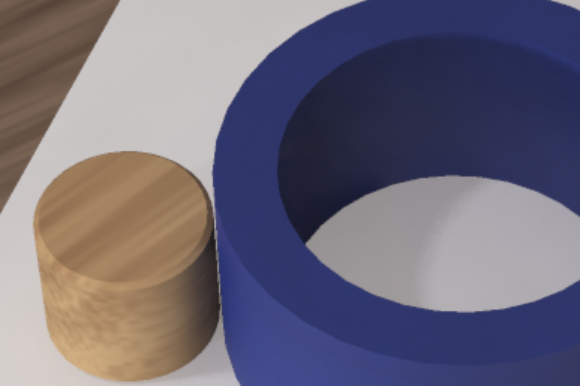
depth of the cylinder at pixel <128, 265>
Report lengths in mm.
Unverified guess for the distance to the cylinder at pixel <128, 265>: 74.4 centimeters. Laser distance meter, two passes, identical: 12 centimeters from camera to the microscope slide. approx. 653 mm
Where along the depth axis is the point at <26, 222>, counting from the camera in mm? approx. 706 mm
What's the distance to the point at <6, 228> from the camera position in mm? approx. 705 mm
